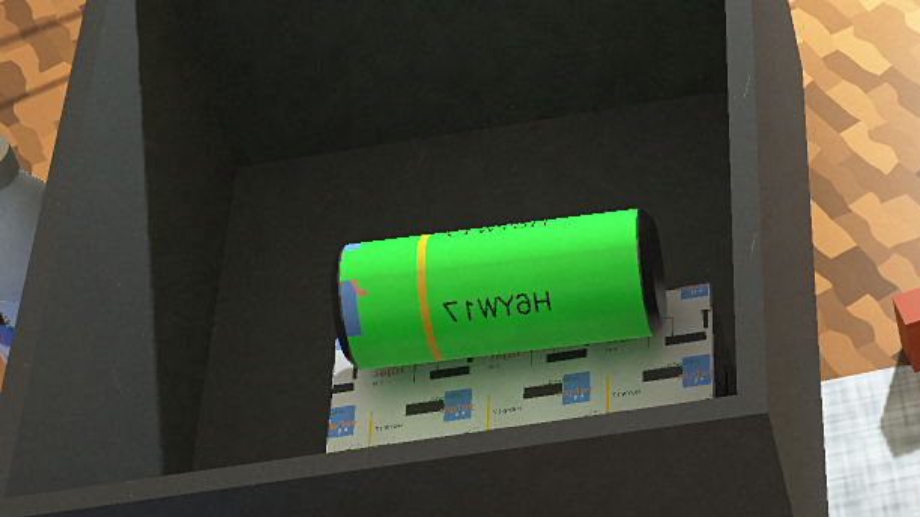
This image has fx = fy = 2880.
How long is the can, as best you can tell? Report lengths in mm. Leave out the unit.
138

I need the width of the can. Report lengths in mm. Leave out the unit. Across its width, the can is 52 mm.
52

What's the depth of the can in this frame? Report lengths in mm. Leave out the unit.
1189

